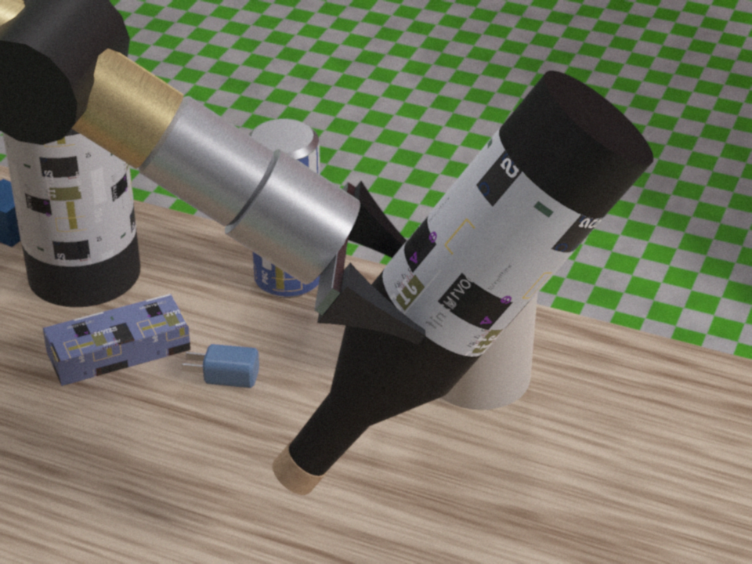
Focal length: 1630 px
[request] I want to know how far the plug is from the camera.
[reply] ~116 centimetres
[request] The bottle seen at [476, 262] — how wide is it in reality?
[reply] ~7.4 centimetres
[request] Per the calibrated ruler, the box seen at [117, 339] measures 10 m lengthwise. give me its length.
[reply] I think there's been a mix-up: it looks like 10.1 centimetres, not 10 m.
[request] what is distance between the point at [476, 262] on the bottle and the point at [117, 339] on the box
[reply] ~37.7 centimetres
